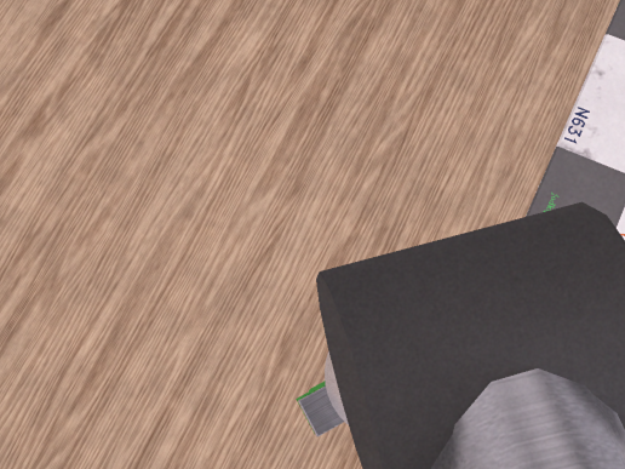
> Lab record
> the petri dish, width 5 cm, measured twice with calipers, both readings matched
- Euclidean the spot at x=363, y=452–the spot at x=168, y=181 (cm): 161
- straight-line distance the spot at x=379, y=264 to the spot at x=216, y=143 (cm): 165
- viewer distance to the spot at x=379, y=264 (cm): 30
